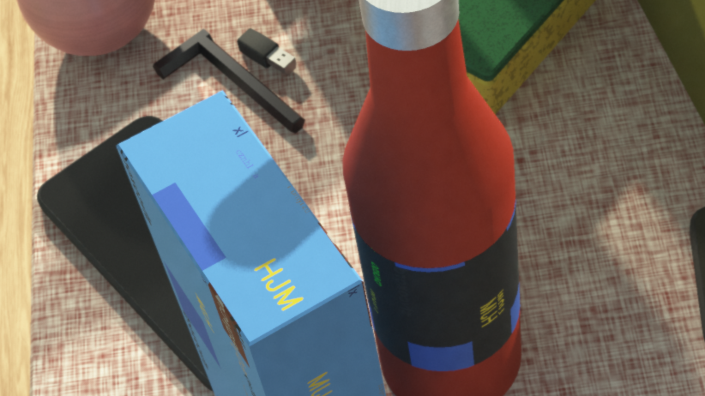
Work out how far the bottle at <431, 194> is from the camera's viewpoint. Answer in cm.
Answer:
Maybe 50.8 centimetres.
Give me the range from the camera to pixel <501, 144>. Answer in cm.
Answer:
That's 52.1 centimetres.
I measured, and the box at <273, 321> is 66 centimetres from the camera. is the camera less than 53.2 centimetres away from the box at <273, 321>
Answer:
no
